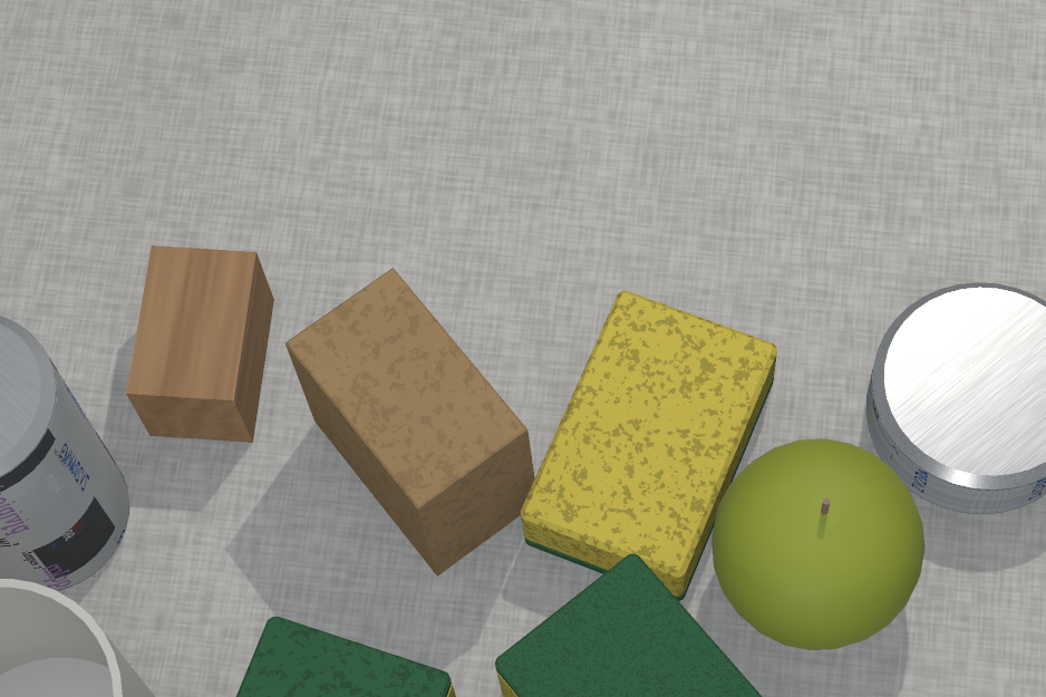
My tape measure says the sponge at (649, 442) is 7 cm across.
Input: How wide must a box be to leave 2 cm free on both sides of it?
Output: 11 cm
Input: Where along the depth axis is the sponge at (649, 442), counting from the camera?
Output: 85 cm
